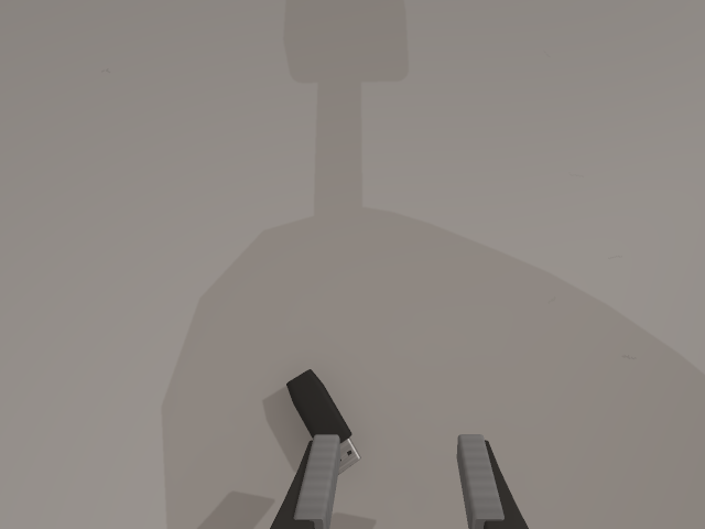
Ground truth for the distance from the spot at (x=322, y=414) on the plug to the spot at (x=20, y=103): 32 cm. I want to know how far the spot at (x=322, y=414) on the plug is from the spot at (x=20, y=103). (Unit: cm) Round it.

32 cm

